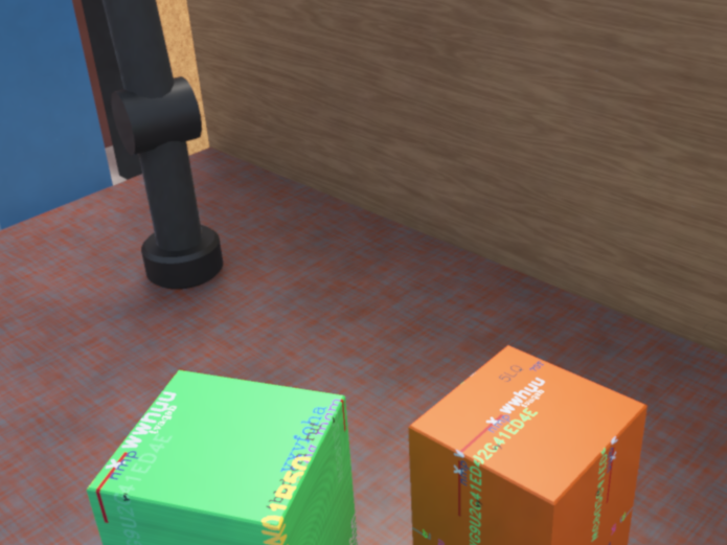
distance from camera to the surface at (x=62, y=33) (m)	1.949
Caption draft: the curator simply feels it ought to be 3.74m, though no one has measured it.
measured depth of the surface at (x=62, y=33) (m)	1.949
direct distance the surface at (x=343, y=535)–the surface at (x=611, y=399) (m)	0.128
